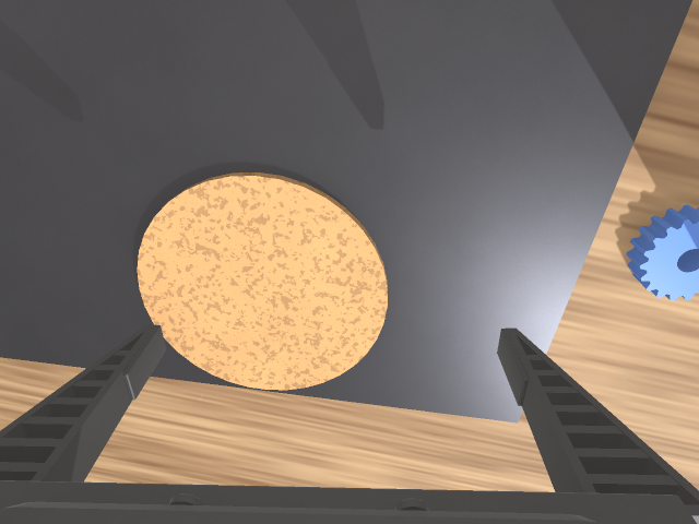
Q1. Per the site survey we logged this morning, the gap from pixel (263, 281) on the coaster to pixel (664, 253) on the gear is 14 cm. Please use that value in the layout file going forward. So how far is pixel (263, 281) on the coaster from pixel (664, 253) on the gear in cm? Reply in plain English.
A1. It's 14 cm.

